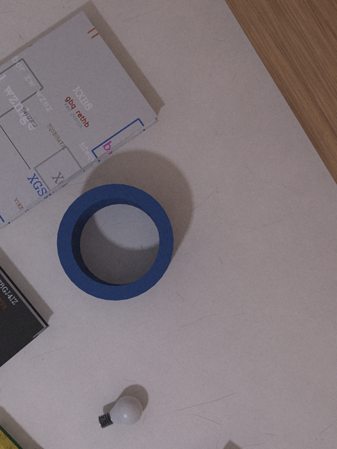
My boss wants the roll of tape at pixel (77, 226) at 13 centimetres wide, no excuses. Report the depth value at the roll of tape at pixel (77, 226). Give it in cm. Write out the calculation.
Real span ≈ 10.0 cm
Opposite edges: (63, 268), (167, 216)
Apparent span = √((167 − 63)² + (268 − 216)²) = 116 px
Focal length ≈ 570 px
Distance from the camera = focal length × real span ÷ apparent span = 570 × 10.0 ÷ 116 = 49.1 cm
